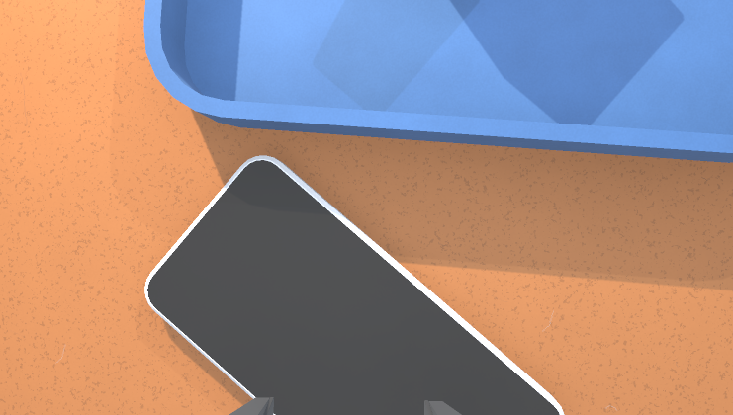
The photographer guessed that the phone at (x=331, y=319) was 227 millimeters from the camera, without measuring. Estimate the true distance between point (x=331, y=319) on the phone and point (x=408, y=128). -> Around 78 millimeters, point to point.
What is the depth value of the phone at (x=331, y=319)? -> 178 millimeters or so.
